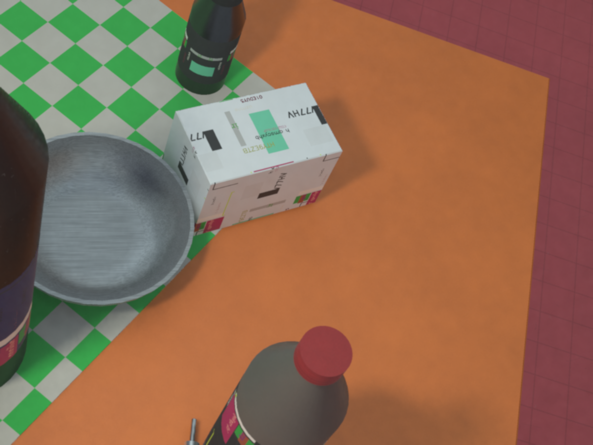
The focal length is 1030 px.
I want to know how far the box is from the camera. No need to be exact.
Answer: 30 inches
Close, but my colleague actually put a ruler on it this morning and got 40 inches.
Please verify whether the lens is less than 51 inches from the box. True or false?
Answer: true
